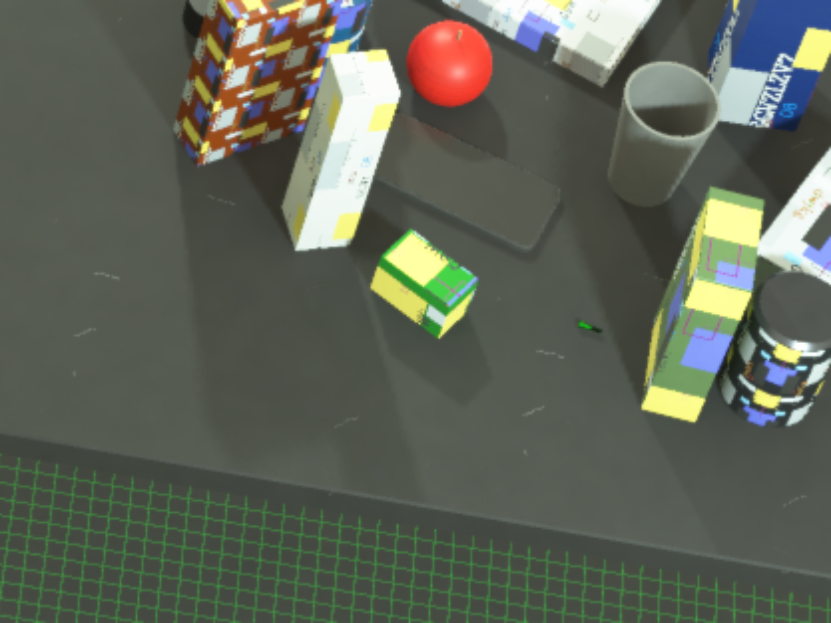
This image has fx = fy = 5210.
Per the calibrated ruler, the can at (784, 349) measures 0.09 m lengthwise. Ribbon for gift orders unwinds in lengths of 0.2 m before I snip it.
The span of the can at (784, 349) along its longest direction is 0.09 m.
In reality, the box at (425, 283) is 0.06 m wide.
